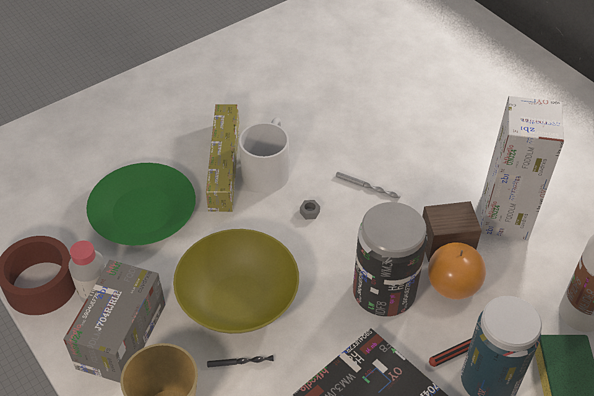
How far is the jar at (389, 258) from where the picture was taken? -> 0.99 m.
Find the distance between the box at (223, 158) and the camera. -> 1.21 m.
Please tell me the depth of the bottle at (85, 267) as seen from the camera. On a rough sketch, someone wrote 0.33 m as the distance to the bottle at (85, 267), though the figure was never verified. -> 1.04 m.
